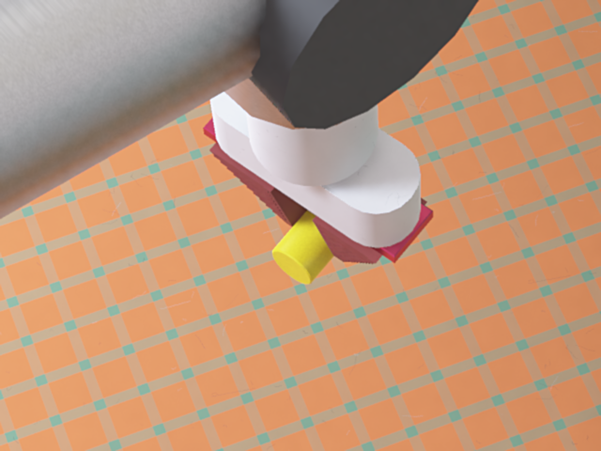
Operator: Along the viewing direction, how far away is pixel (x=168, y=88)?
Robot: 69.2 centimeters
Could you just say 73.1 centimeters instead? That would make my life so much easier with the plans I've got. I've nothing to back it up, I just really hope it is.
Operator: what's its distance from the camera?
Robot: 69.2 centimeters
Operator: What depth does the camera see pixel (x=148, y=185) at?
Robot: 114.3 centimeters
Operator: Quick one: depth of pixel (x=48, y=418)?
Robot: 108.9 centimeters
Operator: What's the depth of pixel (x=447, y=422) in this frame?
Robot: 108.7 centimeters
